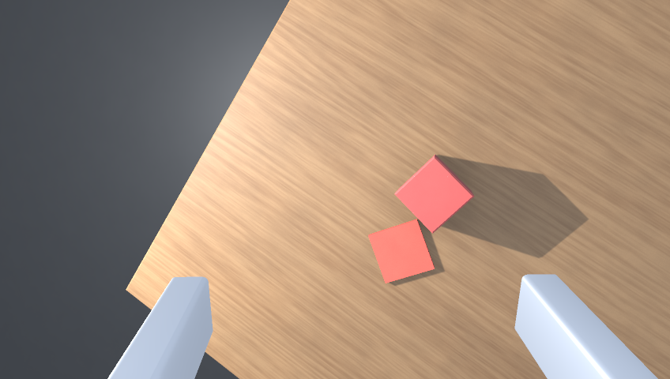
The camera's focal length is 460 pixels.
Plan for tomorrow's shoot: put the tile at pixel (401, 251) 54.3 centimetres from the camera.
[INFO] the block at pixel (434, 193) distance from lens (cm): 39.7
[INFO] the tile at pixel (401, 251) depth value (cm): 45.2
